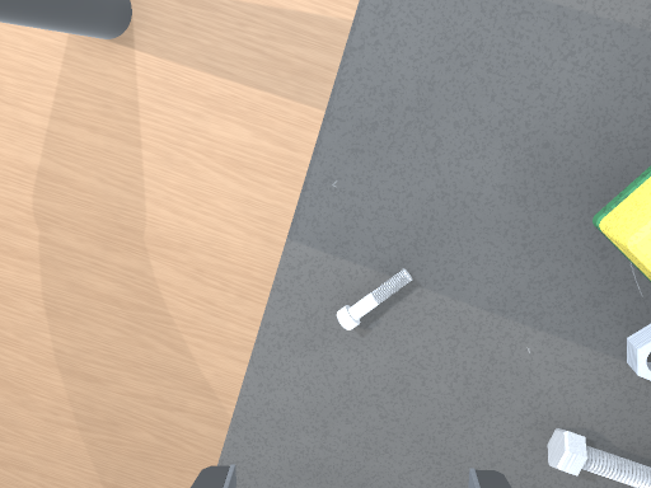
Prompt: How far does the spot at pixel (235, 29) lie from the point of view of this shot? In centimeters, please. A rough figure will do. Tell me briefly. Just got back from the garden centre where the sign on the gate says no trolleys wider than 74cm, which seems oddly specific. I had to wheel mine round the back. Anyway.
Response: Looks like 81cm.

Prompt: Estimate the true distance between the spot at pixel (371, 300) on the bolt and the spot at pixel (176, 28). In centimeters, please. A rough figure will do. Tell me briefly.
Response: ~75cm

